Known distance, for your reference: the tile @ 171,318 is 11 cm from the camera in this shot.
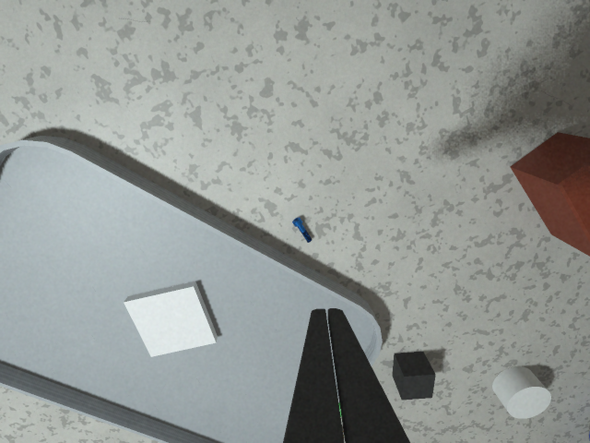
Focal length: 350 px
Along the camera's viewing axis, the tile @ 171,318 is 11 cm out.
